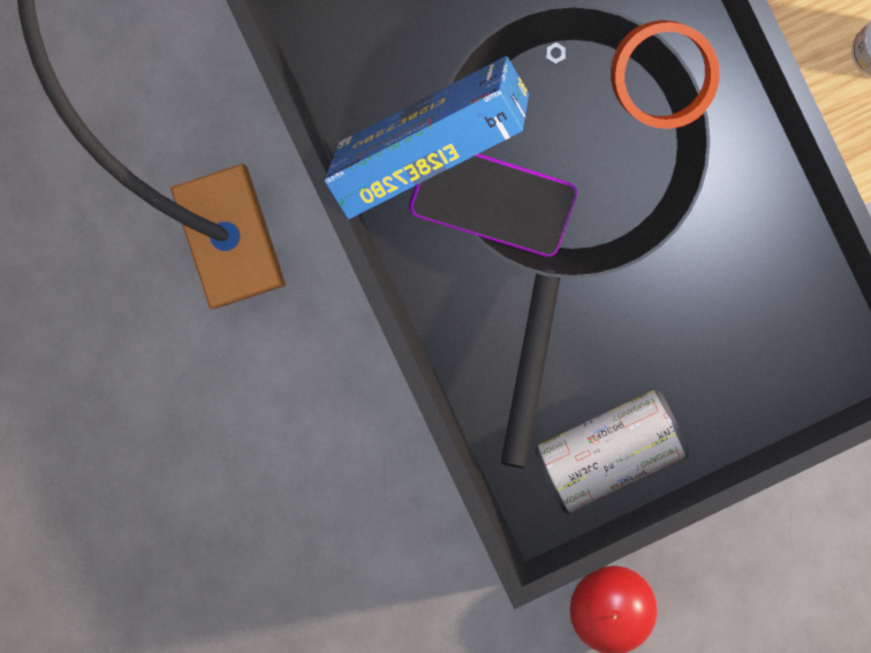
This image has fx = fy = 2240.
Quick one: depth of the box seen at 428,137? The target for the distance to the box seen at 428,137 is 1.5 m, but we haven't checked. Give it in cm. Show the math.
Actual span ≈ 18.0 cm
Edges: (329, 188), (524, 88)
Span in the image = √((524 - 329)² + (188 - 88)²) = 219 px
Distance from the camera = focal length × actual span / span in the image = 2240 × 18.0 / 219 = 184.1 cm
